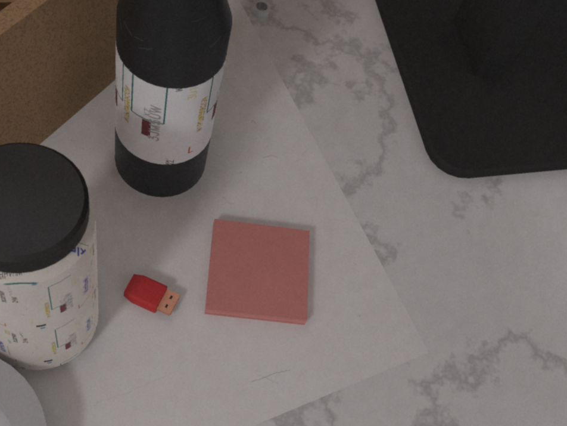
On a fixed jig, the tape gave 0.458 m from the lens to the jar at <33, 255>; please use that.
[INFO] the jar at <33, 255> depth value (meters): 0.458
